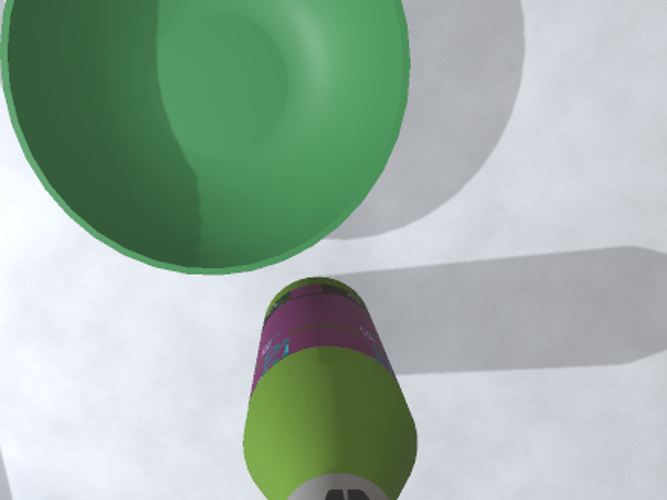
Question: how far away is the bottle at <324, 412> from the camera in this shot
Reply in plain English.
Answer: The distance between the lens and the bottle at <324, 412> is 16.1 centimeters.

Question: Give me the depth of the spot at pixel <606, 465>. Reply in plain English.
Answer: The spot at pixel <606, 465> sits 32.2 centimeters from the camera.

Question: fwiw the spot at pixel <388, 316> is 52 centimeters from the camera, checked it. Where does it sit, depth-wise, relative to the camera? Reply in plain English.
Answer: The camera is separated from the spot at pixel <388, 316> by 52 centimeters.

